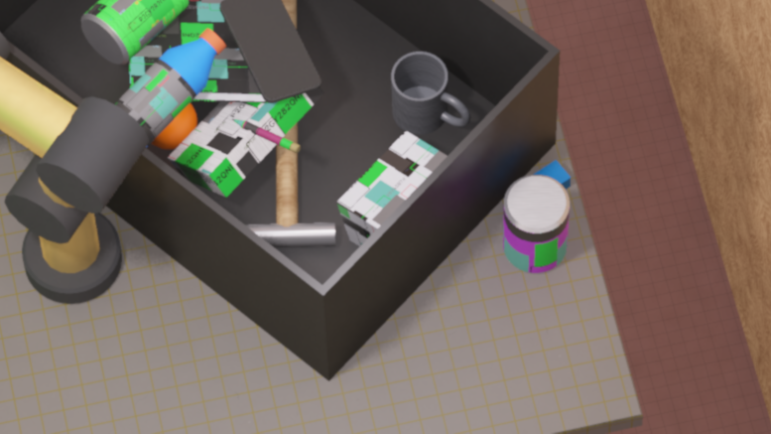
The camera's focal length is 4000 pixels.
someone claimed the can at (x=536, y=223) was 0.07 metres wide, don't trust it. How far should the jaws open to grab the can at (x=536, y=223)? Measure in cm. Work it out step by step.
Distance from the camera ≈ 449.4 cm
Opposite edges: (503, 223), (568, 223)
Span in pixels = 568 - 503 = 65 px
Real span = distance from the camera · span in pixels / focal length = 449.4 · 65 / 4000 = 7.3 cm
